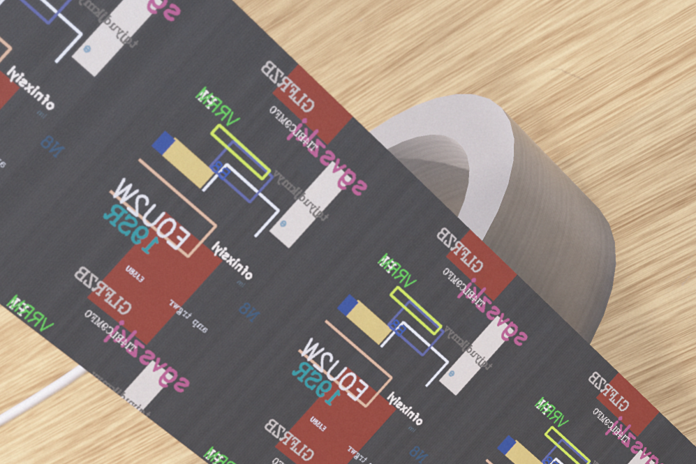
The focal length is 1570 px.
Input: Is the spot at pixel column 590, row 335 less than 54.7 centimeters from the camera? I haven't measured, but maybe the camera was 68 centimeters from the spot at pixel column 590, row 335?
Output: yes
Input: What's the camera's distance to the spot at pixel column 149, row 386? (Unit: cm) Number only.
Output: 29.4
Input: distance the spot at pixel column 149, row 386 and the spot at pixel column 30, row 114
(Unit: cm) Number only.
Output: 5.7
